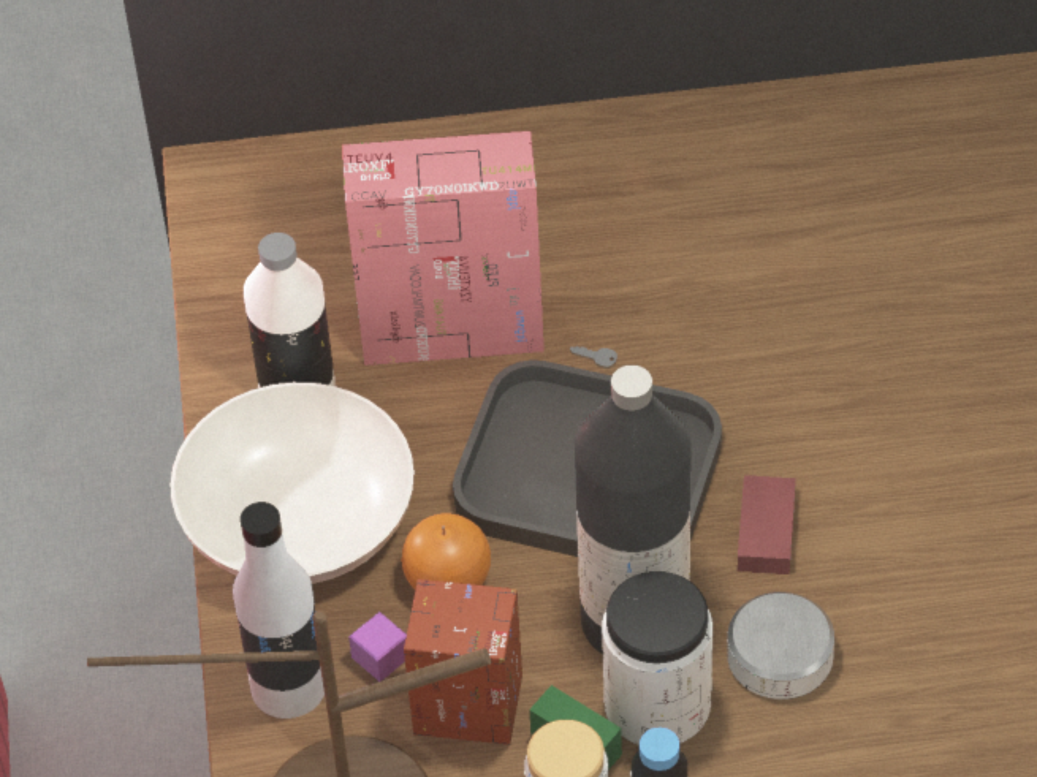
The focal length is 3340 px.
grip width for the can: 0.08 m
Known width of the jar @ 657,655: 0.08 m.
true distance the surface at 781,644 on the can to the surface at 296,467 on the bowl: 0.43 m
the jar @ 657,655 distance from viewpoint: 2.45 m
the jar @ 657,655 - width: 0.08 m
